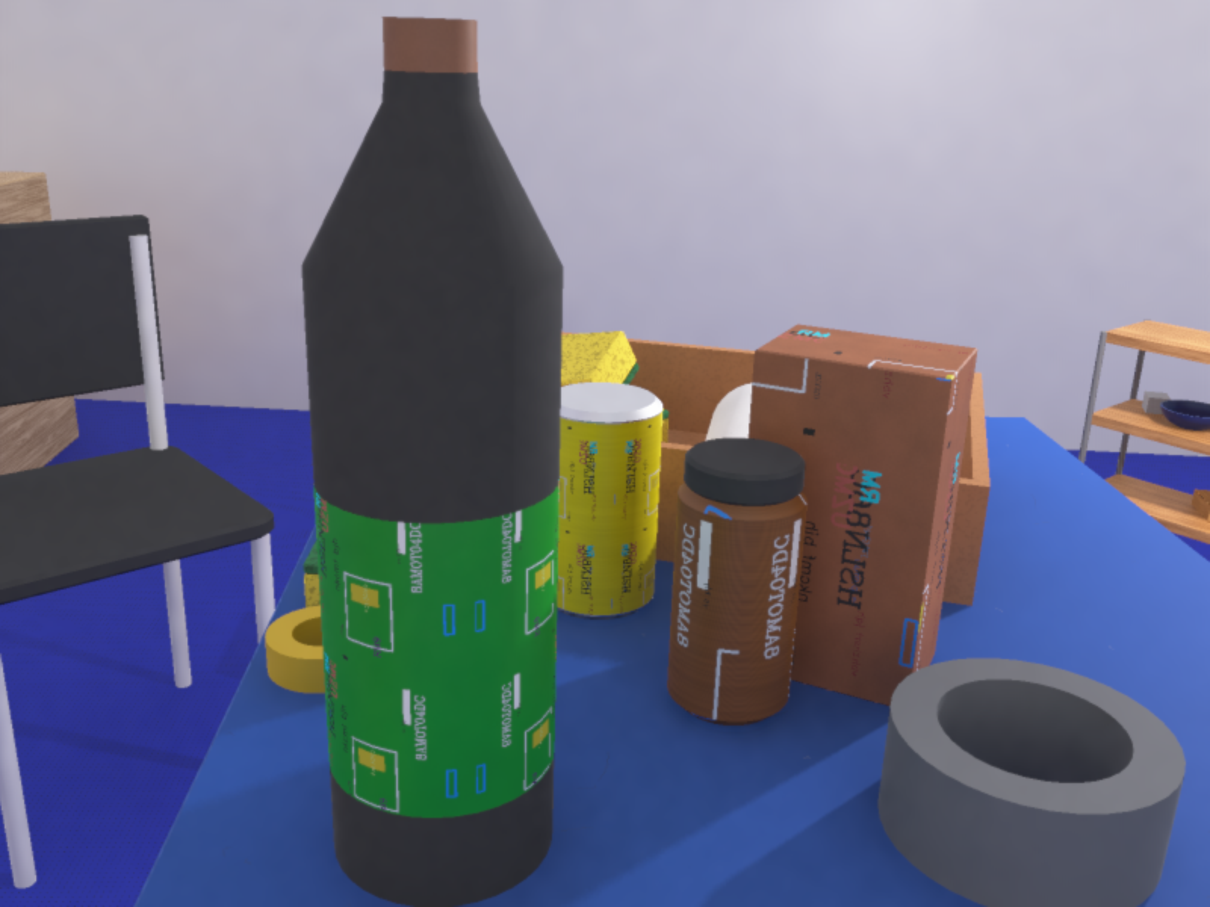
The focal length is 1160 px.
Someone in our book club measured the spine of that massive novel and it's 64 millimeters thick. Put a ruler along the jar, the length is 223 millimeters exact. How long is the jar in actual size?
223 millimeters.

